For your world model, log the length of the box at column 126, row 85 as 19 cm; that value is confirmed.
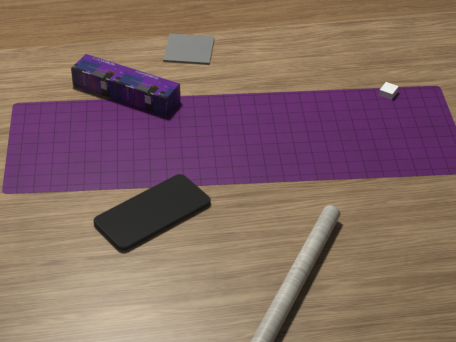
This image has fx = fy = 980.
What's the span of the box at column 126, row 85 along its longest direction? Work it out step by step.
Real size = 19.0 cm (as stated)
Answer: 19.0 cm
